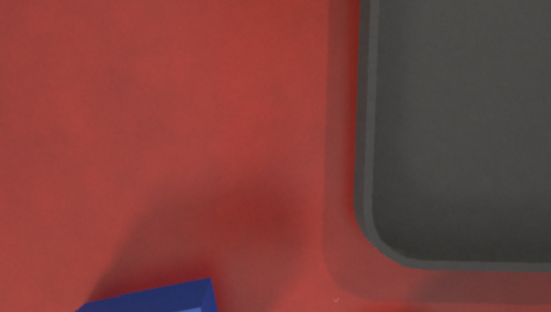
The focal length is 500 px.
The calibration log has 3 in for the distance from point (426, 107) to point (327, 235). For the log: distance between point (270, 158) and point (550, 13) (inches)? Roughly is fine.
Around 6 in
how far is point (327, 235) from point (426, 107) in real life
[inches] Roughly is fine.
3 in
